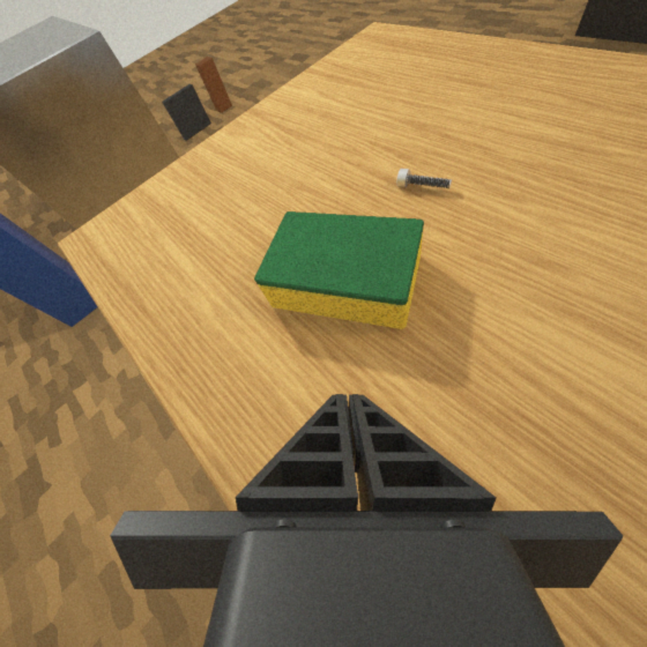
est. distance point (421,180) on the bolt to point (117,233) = 32 cm
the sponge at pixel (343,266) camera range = 20 cm
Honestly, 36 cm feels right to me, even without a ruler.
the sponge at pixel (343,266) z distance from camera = 20 cm
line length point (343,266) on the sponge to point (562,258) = 15 cm
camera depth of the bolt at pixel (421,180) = 27 cm
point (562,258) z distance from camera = 22 cm
